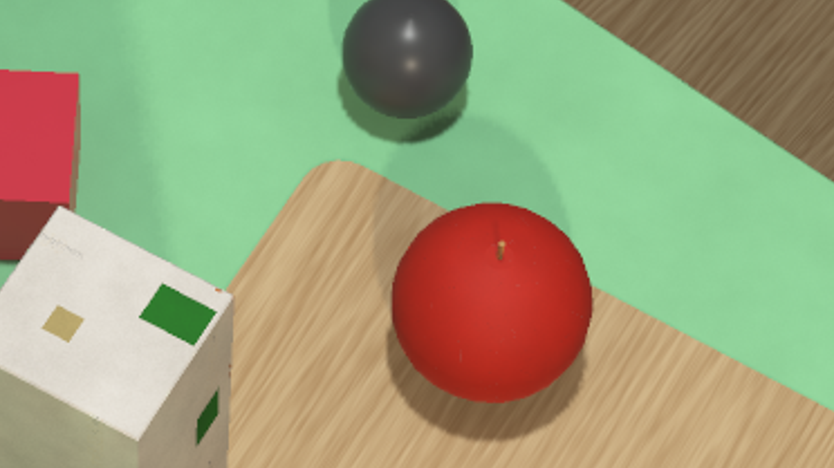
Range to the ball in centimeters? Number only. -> 140.3
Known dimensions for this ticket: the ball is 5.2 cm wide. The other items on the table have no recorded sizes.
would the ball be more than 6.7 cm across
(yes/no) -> No
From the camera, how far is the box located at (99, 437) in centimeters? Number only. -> 115.9
